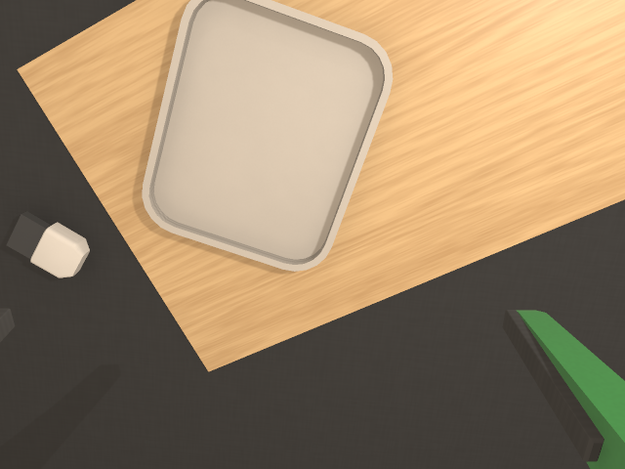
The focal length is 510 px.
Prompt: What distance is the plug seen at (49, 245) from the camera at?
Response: roughly 303 millimeters

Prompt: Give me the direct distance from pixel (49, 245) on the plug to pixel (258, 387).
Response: roughly 160 millimeters

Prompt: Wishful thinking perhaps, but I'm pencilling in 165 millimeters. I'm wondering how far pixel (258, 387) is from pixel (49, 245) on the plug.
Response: roughly 160 millimeters

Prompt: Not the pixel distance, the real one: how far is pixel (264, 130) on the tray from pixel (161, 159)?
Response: roughly 62 millimeters

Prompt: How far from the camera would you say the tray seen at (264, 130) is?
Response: roughly 285 millimeters

